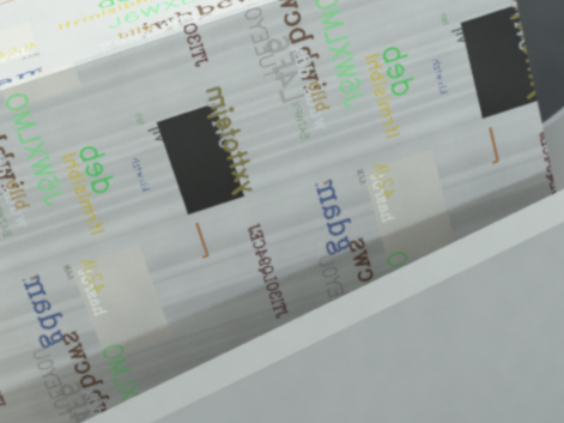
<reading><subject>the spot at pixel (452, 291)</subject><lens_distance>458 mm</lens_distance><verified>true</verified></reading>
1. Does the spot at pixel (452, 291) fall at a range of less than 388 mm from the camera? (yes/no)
no
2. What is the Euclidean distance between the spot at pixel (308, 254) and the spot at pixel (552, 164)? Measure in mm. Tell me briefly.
264 mm
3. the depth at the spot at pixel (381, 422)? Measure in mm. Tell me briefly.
467 mm from the camera.
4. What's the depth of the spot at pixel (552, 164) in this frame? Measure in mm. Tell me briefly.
Depth: 742 mm.
